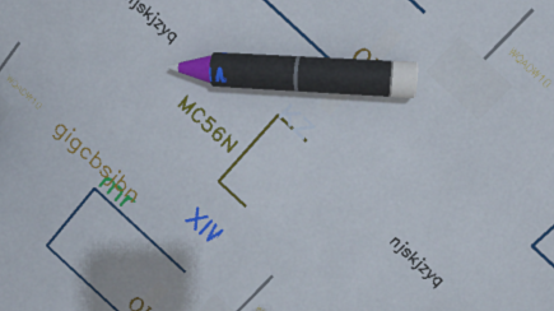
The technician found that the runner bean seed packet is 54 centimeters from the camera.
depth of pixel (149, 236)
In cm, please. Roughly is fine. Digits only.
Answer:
37
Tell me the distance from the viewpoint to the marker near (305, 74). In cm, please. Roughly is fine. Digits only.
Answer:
32
